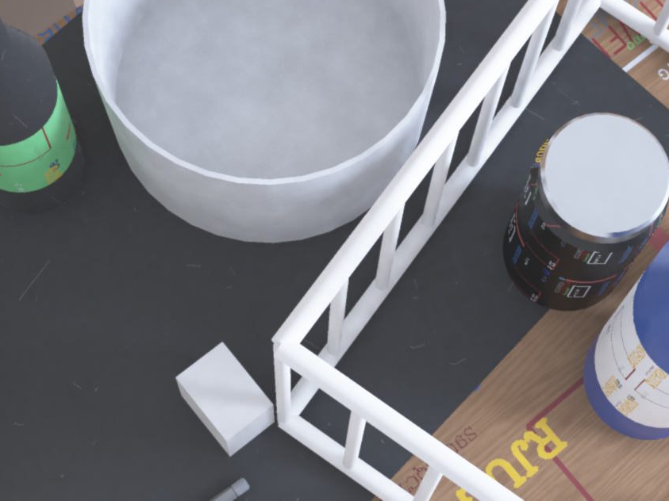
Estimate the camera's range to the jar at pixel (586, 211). Approx. 83.2 cm
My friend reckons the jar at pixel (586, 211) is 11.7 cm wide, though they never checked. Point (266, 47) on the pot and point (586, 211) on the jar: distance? Approx. 27.1 cm
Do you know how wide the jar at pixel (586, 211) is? Approx. 7.2 cm
